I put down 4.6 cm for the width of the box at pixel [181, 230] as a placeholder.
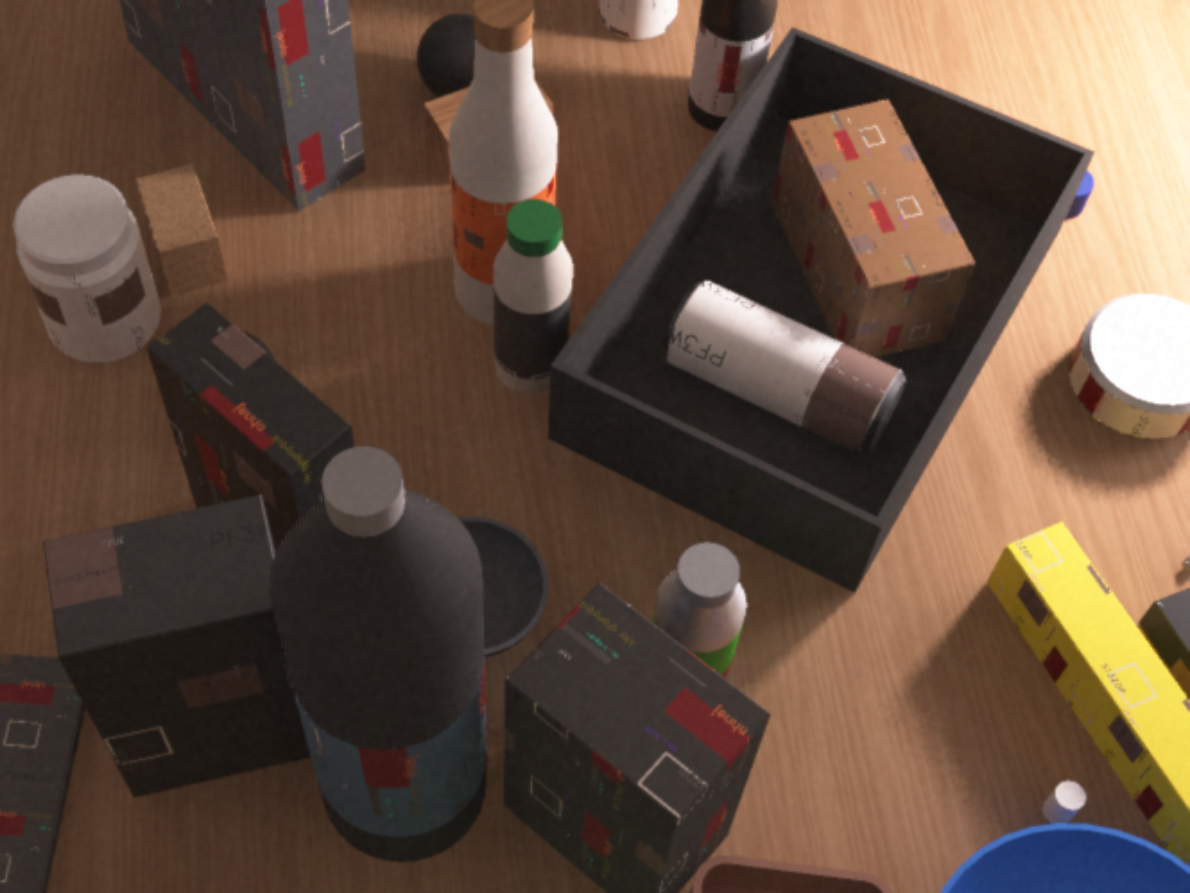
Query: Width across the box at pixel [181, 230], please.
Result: approximately 3.7 cm
